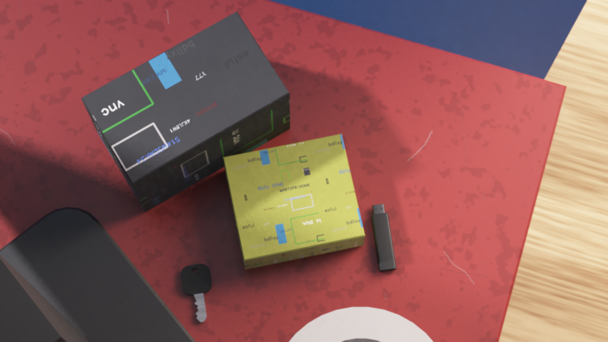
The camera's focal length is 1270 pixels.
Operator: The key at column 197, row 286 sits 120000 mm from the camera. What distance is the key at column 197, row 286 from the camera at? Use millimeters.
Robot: I think there's been a mix-up: it looks like 855 mm, not 120000 mm.
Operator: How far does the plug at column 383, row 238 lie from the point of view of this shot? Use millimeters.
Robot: 862 mm
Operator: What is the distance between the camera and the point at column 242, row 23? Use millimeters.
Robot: 831 mm
